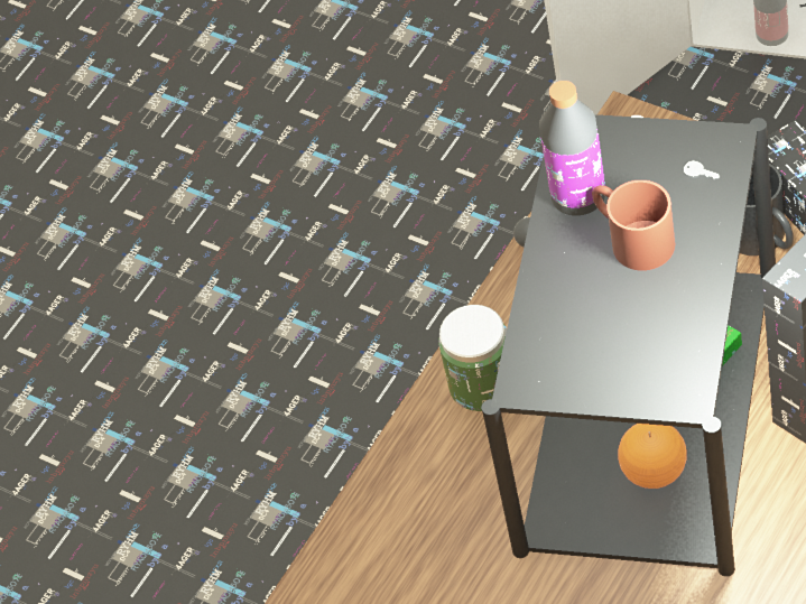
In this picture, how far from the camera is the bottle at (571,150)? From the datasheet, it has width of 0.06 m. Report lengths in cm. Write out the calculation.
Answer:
True size ≈ 6.0 cm, as given
Opposite edges: (544, 152), (598, 143)
Size in the image = √((598 - 544)² + (152 - 143)²) = 55 px
Focal length ≈ 2890 px
Distance = focal length × true size / size in the image = 2890 × 6.0 / 55 = 315.3 cm
